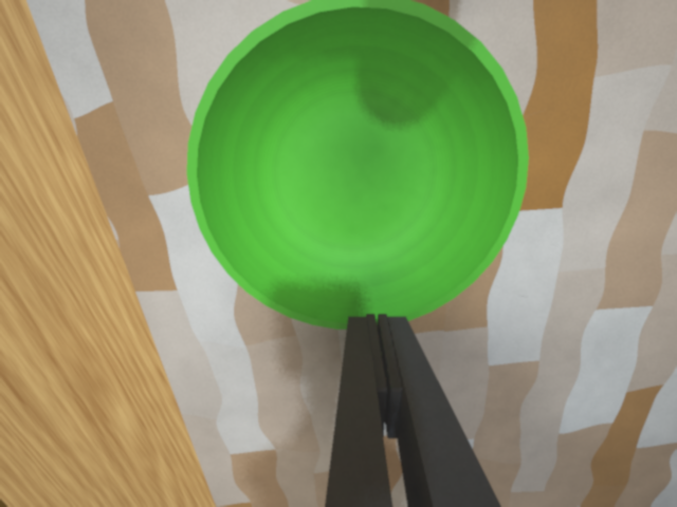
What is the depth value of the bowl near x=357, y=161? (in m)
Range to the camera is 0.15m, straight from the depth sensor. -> 0.15
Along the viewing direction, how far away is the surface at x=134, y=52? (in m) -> 0.137
